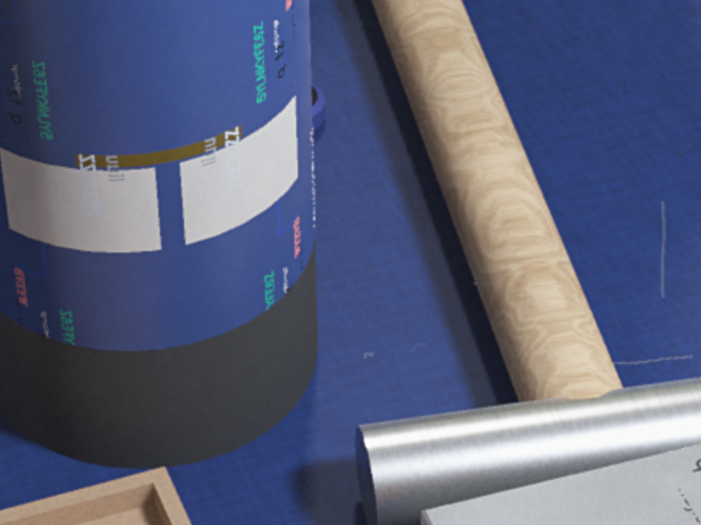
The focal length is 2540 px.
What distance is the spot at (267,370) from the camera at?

about 630 mm

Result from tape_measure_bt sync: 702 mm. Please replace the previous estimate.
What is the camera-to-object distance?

702 mm

